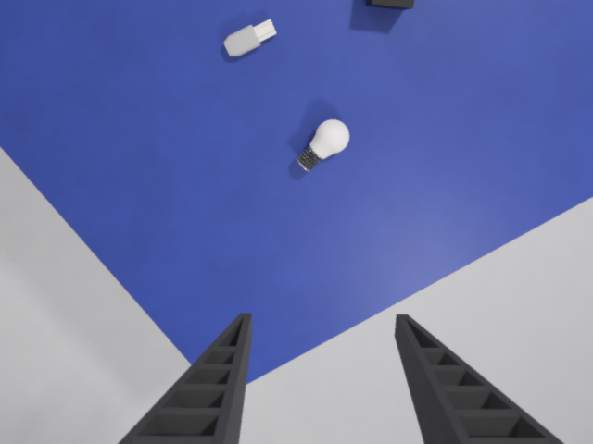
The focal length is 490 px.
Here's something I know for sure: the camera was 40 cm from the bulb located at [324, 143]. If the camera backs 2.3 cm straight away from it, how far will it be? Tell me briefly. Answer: That would be 42.3 cm.
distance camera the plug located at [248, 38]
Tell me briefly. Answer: The camera is 38.3 cm from the plug located at [248, 38].
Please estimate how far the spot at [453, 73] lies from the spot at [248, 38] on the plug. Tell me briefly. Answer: It comes to 17.1 cm.
